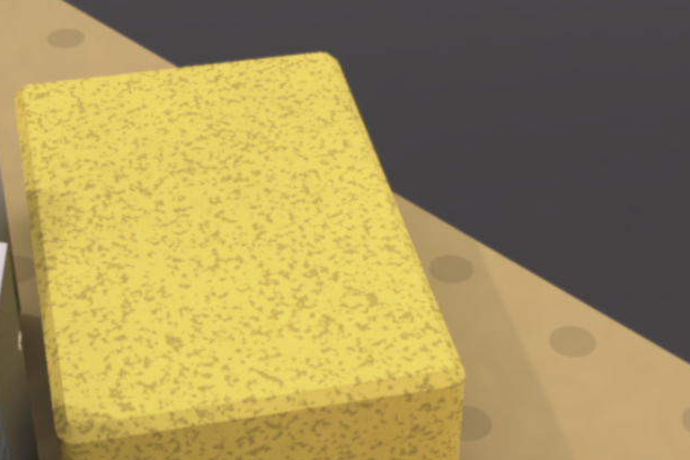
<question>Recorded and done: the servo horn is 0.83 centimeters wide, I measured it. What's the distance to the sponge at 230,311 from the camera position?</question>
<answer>28.3 centimeters.</answer>
